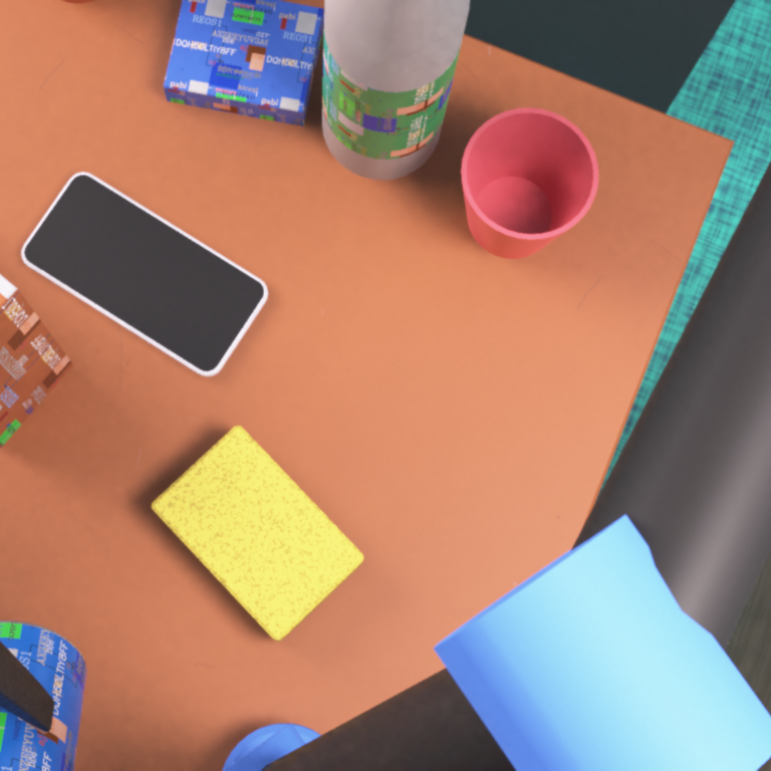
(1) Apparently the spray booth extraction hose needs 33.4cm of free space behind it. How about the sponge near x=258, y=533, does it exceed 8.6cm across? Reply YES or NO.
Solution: NO
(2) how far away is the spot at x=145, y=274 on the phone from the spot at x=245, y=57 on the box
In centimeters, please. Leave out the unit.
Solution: 15
